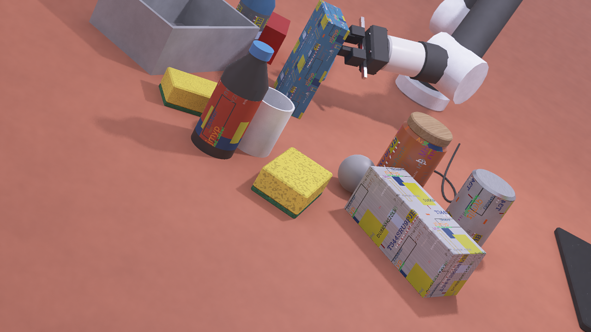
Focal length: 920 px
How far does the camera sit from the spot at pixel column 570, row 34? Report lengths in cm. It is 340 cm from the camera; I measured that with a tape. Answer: It's 340 cm.
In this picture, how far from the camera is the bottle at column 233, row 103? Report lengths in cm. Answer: 119.6 cm.
